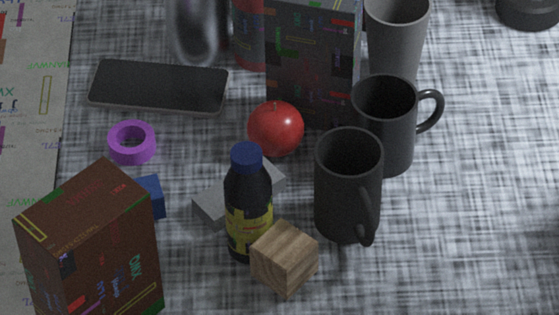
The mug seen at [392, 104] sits 52.7 inches from the camera.
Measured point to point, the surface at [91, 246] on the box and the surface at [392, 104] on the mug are 15.9 inches apart.
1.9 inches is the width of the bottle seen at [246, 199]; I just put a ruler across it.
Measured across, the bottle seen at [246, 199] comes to 1.9 inches.
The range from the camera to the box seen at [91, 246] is 45.1 inches.
